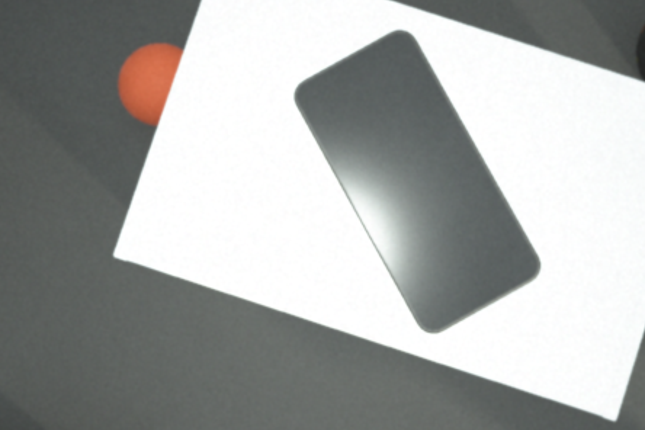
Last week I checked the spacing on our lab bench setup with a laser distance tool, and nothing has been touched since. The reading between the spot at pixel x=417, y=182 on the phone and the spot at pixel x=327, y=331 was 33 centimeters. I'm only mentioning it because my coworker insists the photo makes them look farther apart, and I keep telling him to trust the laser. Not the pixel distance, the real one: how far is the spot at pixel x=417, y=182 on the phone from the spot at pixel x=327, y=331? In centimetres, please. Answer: The straight-line distance between the spot at pixel x=417, y=182 on the phone and the spot at pixel x=327, y=331 is 33 centimeters.
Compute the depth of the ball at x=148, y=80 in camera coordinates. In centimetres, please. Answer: The ball at x=148, y=80 is at a depth of 111.4 centimeters.
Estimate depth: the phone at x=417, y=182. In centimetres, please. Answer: The distance between the lens and the phone at x=417, y=182 is 83.9 centimeters.
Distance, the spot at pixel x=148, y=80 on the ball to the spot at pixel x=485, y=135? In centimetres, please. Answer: Between the spot at pixel x=148, y=80 on the ball and the spot at pixel x=485, y=135, the distance is 33.8 centimeters.
